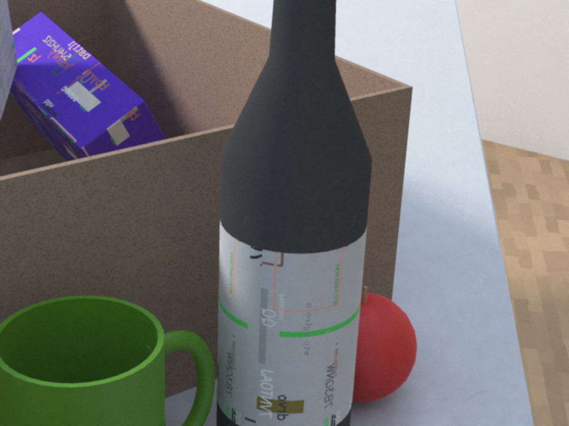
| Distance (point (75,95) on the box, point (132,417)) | 381 millimetres |
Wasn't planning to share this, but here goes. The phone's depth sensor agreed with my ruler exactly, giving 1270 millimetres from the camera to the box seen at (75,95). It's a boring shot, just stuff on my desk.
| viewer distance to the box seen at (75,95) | 1270 millimetres |
